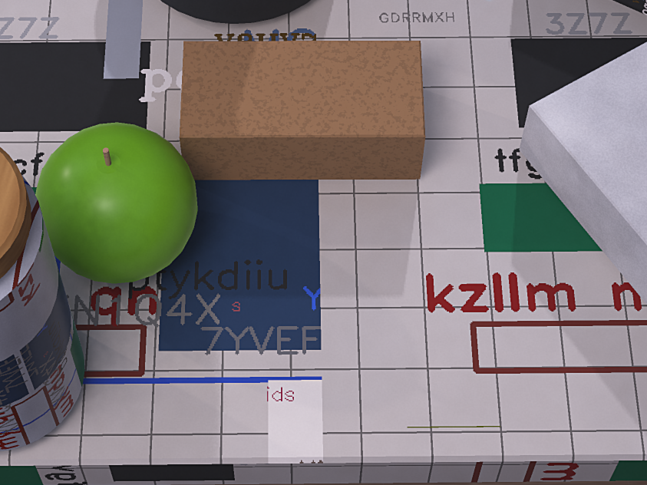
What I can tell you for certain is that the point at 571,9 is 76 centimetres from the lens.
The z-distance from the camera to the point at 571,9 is 76 centimetres.
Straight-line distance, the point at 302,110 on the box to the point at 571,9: 16 centimetres.
